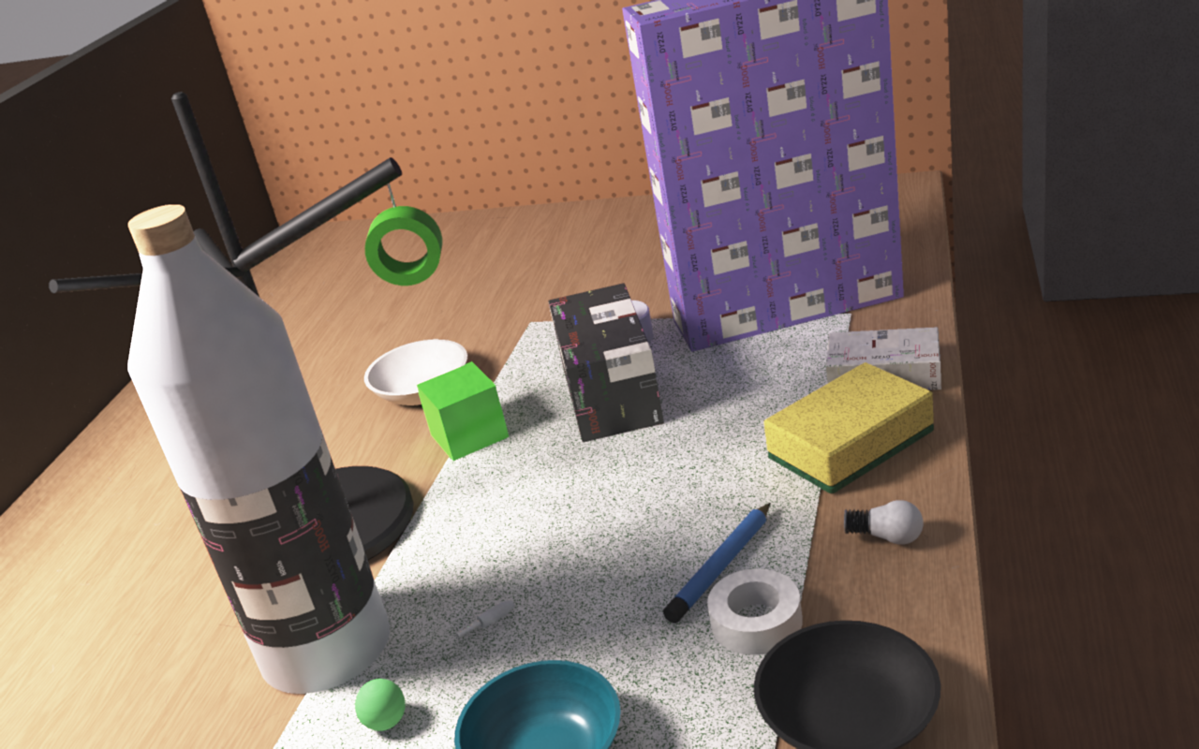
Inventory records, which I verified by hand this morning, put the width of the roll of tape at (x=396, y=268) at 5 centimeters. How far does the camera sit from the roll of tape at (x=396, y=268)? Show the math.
True span = 5.0 cm (from the question)
Opposite edges: (368, 233), (440, 257)
Apparent span = sqrt((440 - 368)**2 + (257 - 233)**2) = 76 px
Focal length ~ 1210 px
Distance = focal length * true span / apparent span = 1210 * 5.0 / 76 = 79.6 cm
